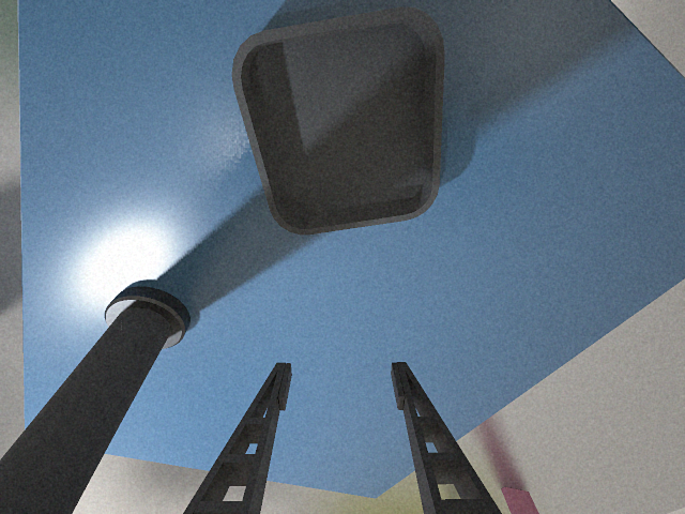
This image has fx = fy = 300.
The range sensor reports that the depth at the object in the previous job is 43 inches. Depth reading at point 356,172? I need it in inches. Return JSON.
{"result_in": 11.3}
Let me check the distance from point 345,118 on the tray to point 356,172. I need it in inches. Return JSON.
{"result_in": 1.9}
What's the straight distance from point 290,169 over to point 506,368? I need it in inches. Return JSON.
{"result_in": 17.5}
